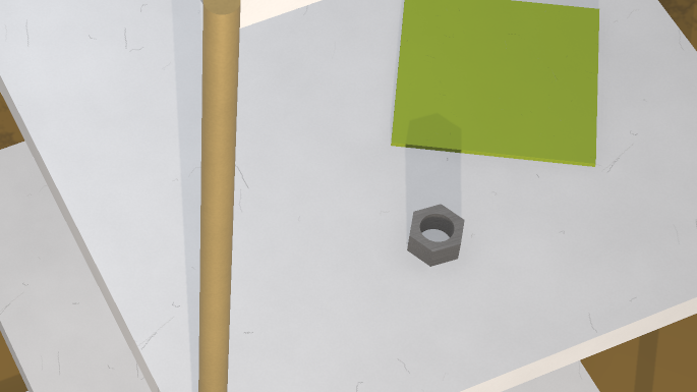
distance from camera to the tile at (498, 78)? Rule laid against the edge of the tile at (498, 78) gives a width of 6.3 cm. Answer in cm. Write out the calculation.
Real size ≈ 6.3 cm (as stated)
Endpoints: (398, 68), (597, 87)
Size in pixels = √((597 - 398)² + (87 - 68)²) = 200 px
Focal length ≈ 2080 px
Depth = focal length · real size / size in pixels = 2080 · 6.3 / 200 = 65.5 cm
